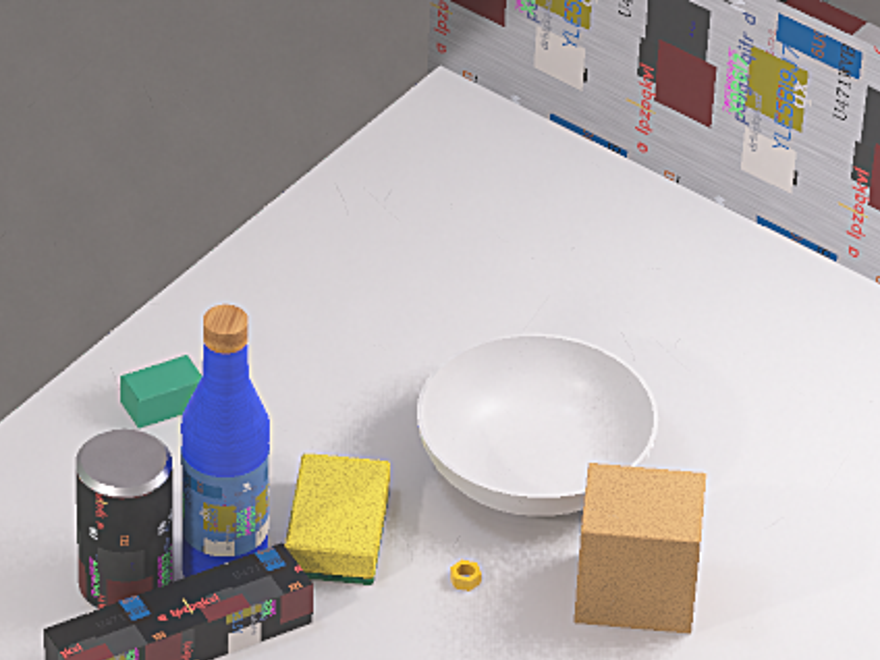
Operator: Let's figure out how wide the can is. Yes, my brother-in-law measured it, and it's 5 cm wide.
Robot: 5 cm.
